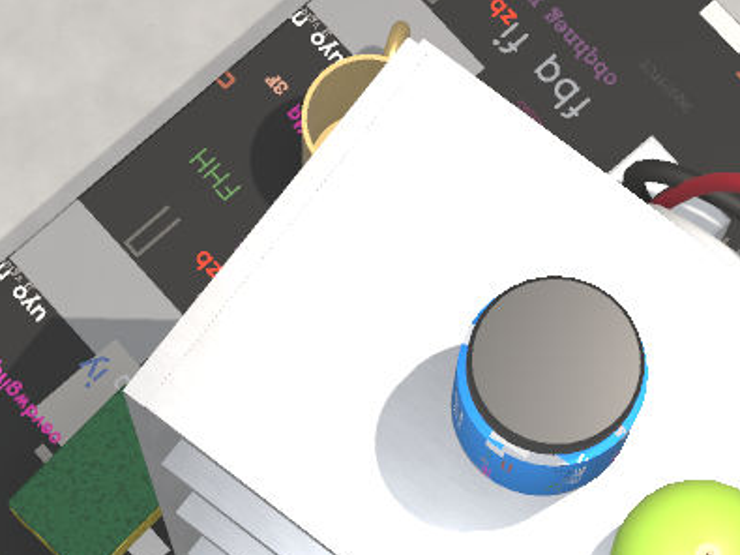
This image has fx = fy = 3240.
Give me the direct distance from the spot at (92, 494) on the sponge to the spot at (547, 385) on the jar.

About 0.66 meters.

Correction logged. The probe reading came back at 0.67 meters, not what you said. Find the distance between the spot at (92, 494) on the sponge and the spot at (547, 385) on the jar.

0.67 meters.

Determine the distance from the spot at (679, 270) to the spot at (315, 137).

About 0.62 meters.

